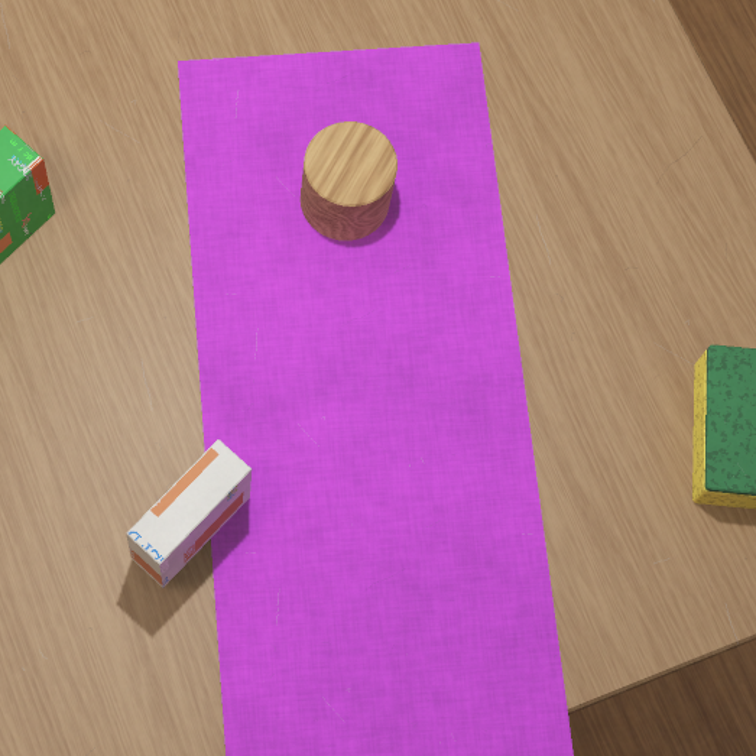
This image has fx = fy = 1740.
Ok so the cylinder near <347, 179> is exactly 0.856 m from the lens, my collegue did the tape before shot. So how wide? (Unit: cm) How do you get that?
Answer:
Distance = 85.6 cm (given)
Edge pixels: (302, 171), (391, 190)
Size in pixels = sqrt((391 - 302)^2 + (190 - 171)^2) = 91 px
Actual size = distance * size in pixels / focal length = 85.6 * 91 / 1740 = 4.5 cm
